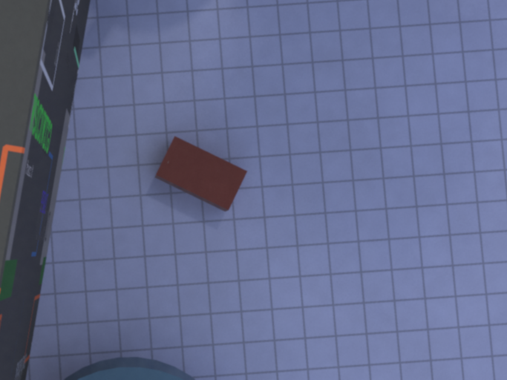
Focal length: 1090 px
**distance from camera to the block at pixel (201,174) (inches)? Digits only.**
21.3

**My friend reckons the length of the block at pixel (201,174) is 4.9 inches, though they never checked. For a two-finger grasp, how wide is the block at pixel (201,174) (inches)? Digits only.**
0.9

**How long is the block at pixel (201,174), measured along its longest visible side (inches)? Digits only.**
1.6

